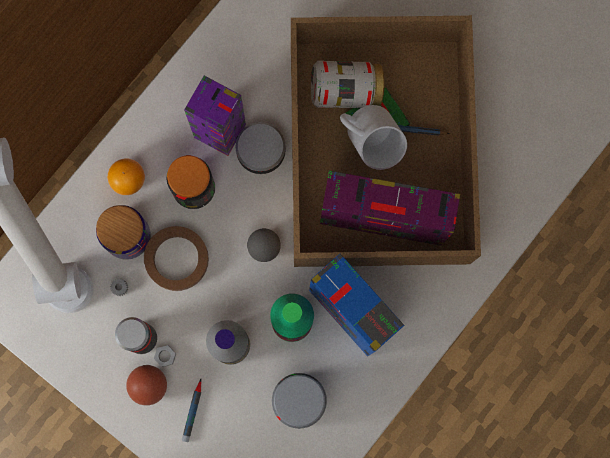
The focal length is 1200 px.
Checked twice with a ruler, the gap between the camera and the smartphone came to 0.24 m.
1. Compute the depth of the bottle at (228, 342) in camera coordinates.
approx. 1.84 m
